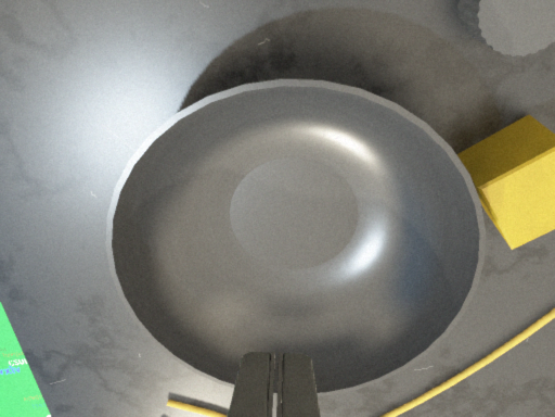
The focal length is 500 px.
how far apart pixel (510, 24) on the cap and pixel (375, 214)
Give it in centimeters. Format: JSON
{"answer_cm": 12.5}
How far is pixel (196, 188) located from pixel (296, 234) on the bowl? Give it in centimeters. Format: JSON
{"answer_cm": 6.8}
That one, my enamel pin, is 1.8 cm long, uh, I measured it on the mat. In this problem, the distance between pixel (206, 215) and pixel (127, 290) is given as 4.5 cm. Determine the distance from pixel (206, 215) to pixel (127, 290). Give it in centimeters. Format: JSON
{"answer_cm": 4.5}
